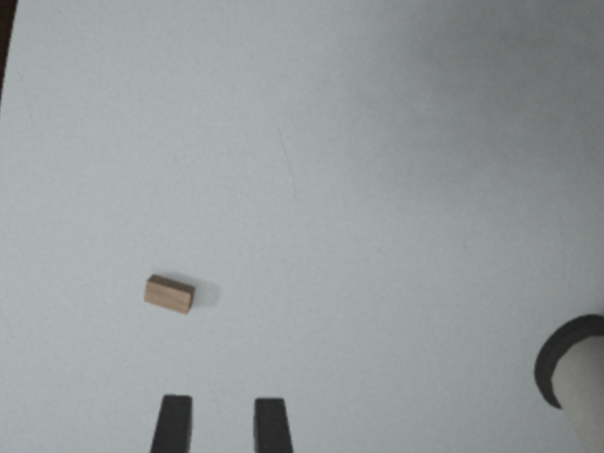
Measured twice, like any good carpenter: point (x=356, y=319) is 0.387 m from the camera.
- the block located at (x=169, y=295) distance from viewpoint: 0.377 m
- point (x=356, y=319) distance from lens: 0.387 m
